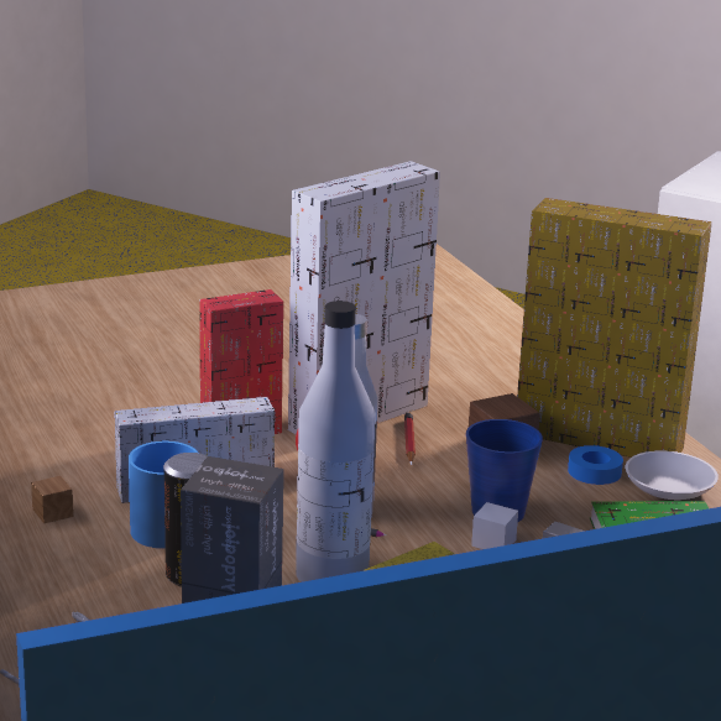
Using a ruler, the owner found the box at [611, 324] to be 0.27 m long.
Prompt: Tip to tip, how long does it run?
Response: 0.27 m.

